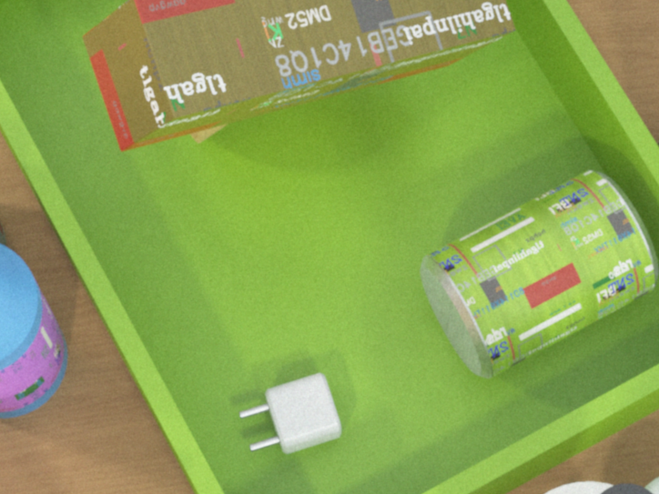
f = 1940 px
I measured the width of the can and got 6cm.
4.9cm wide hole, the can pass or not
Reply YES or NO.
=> NO
